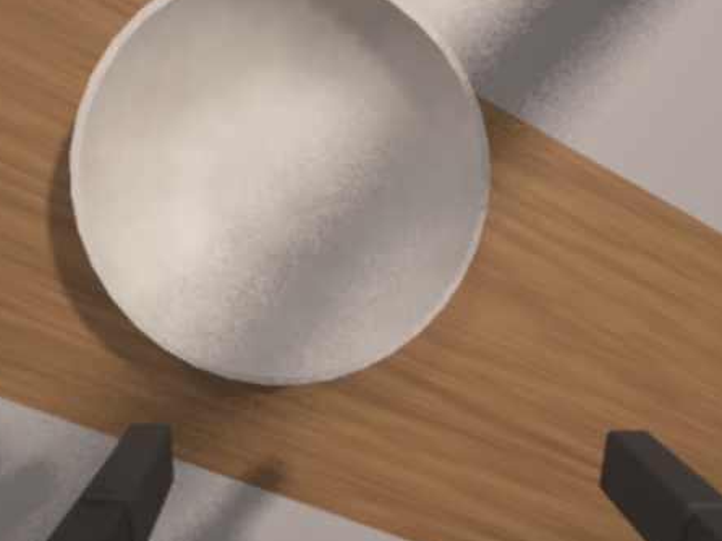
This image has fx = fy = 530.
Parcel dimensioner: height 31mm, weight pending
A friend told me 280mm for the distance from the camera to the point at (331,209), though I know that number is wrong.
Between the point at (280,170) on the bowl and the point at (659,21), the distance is 185mm.
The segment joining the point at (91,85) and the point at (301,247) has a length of 100mm.
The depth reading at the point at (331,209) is 224mm.
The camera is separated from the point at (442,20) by 228mm.
